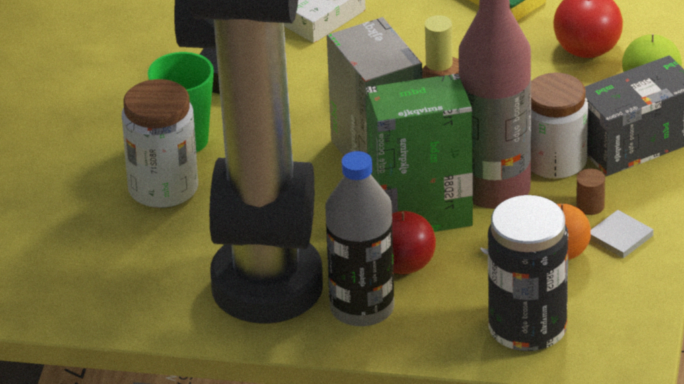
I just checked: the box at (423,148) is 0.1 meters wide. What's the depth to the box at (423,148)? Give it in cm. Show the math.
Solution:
Actual size ≈ 10.0 cm, as given
Edges: (369, 155), (472, 151)
Size in pixels = √((472 − 369)² + (155 − 151)²) = 103 px
Focal length ≈ 3630 px
Depth = focal length × actual size ÷ size in pixels = 3630 × 10.0 ÷ 103 = 352.4 cm
